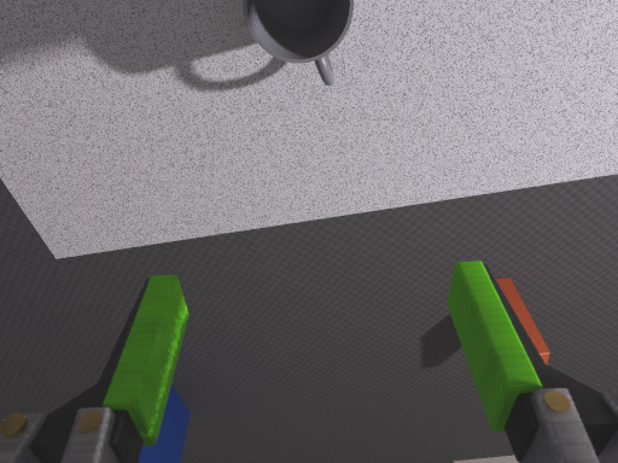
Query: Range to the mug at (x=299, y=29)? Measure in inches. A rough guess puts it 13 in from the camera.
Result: ~16.9 in
